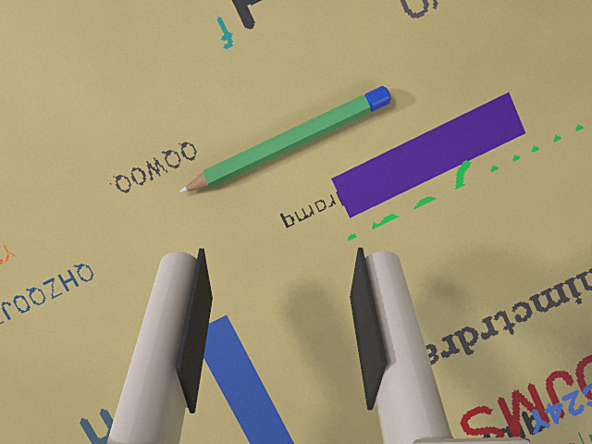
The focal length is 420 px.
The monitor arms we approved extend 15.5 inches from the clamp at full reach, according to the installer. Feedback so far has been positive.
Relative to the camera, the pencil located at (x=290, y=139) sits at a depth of 6.3 inches.
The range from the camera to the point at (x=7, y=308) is 6.9 inches.
